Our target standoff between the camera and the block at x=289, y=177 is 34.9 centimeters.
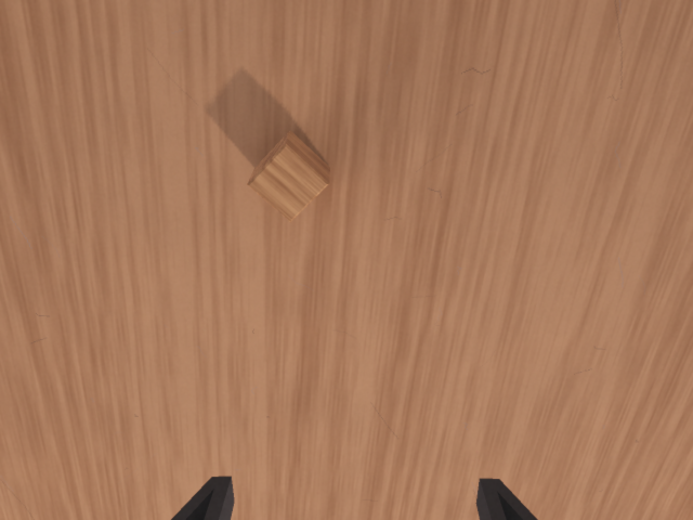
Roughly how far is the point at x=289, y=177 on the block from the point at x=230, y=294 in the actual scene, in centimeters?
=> Around 11 cm.
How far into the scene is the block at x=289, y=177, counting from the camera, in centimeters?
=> Around 30.5 cm.
